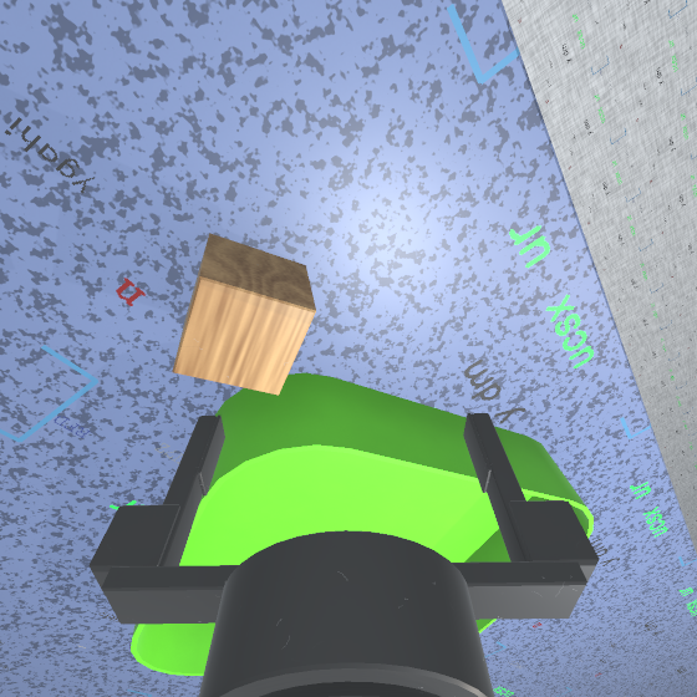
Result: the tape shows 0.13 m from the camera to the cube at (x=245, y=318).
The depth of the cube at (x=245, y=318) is 0.13 m.
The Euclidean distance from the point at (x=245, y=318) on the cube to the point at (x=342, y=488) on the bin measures 0.14 m.
